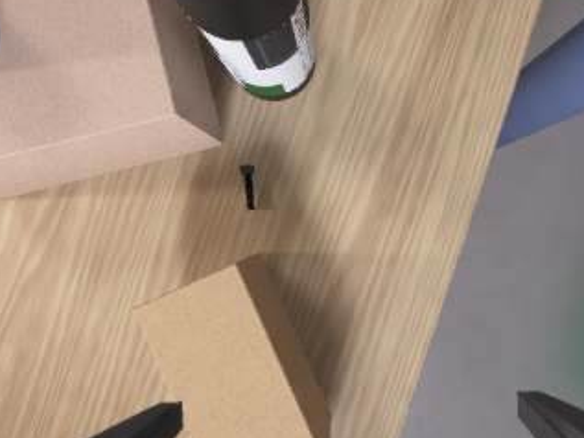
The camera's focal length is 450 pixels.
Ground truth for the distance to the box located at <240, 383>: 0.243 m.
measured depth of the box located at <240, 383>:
0.243 m.
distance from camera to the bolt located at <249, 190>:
0.307 m.
